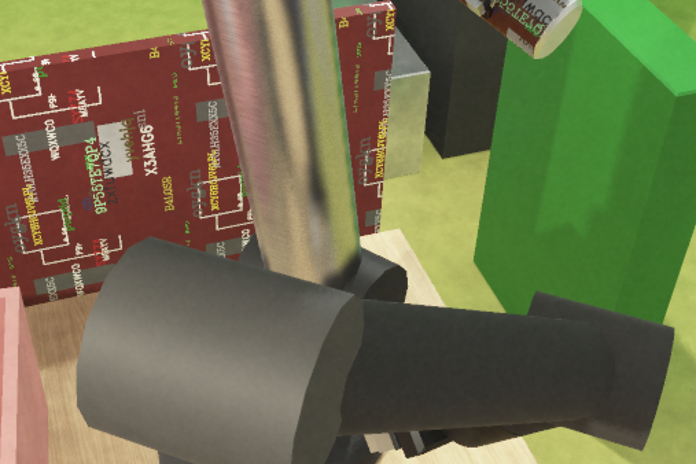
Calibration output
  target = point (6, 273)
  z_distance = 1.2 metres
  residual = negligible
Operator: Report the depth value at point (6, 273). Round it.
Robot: 1.2 metres
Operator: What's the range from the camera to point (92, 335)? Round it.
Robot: About 0.38 metres
